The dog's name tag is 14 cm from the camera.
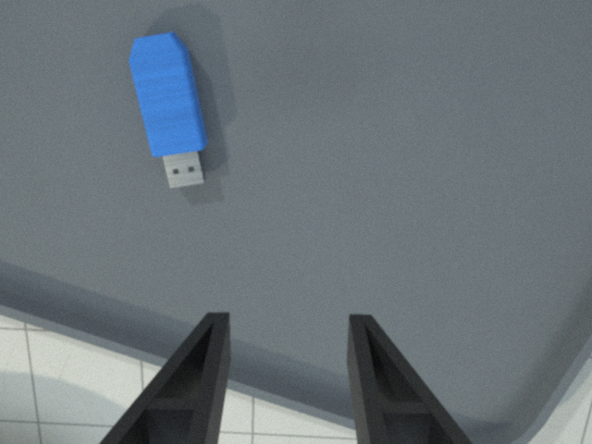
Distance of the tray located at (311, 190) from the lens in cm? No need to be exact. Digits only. 22
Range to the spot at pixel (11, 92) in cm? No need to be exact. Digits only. 21
